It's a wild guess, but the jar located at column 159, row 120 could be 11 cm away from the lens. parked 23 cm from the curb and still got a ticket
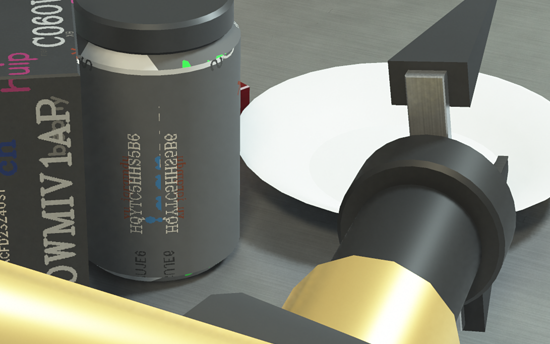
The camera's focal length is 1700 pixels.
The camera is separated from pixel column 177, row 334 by 43 cm.
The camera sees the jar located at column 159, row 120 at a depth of 77 cm.
